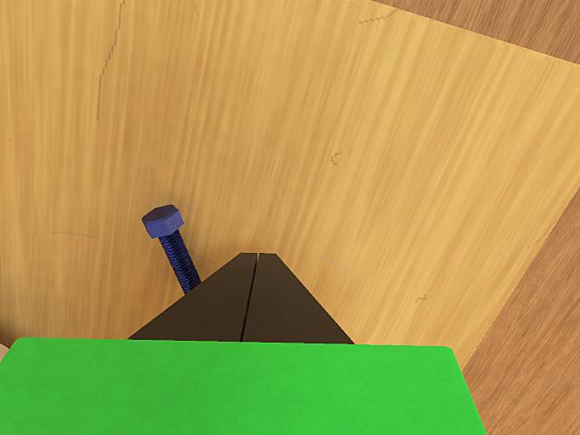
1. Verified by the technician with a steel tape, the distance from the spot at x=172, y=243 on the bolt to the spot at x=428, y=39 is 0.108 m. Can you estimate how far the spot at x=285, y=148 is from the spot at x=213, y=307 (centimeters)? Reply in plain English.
The direct distance between the spot at x=213, y=307 and the spot at x=285, y=148 works out to 6.4 cm.
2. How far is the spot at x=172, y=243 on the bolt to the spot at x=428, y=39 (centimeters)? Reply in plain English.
The distance from the spot at x=172, y=243 on the bolt to the spot at x=428, y=39 is 10.8 cm.
